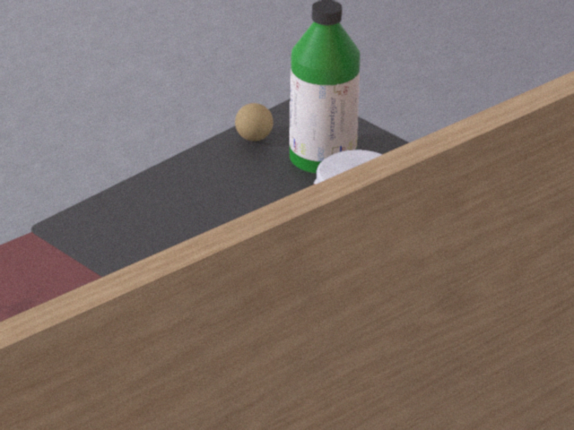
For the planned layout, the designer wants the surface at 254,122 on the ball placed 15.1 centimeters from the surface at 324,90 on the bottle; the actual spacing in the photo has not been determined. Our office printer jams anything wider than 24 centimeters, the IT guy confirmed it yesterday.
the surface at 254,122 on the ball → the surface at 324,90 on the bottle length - 11.1 centimeters.
